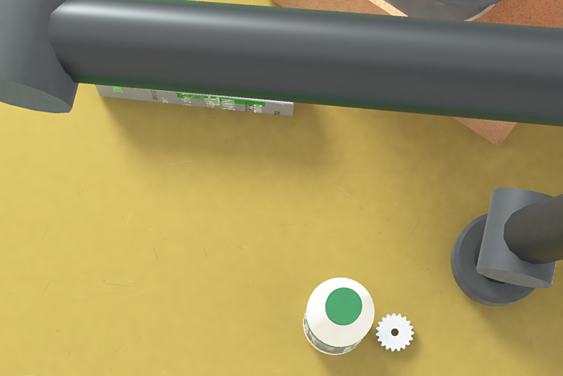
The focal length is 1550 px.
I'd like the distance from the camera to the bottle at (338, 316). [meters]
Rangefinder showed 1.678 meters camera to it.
1.678
